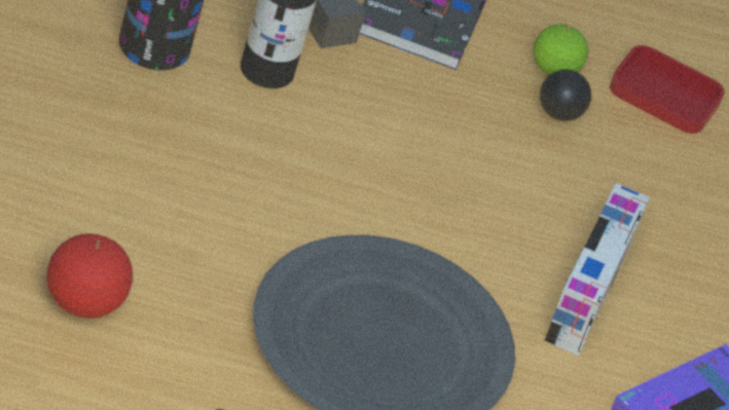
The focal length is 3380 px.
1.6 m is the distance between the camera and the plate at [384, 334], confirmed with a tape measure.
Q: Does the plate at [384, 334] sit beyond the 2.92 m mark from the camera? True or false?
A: false
